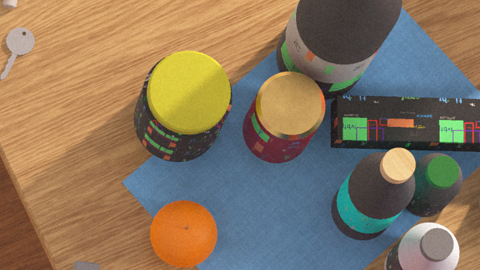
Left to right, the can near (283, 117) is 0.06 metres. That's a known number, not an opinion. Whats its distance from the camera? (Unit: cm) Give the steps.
Physical size ≈ 6.0 cm (your figure)
Edges: (253, 101), (313, 134)
Apparent size = √((313 - 253)² + (134 - 101)²) = 68 px
Focal length ≈ 3210 px
Distance from the camera = focal length · physical size / apparent size = 3210 · 6.0 / 68 = 283.2 cm
